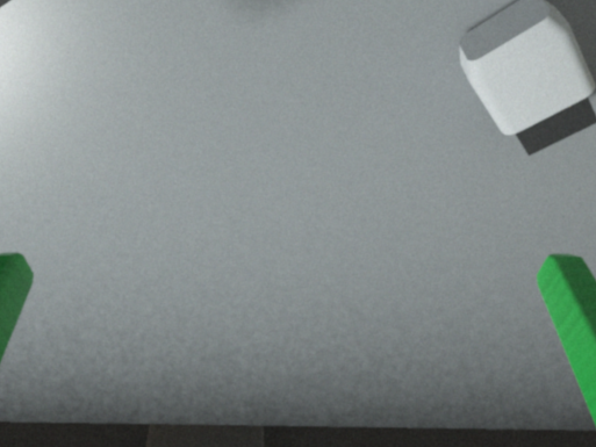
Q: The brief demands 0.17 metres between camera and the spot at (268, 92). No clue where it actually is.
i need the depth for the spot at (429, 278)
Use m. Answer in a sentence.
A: The spot at (429, 278) is at a depth of 0.22 metres.
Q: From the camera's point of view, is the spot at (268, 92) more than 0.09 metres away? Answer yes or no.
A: yes
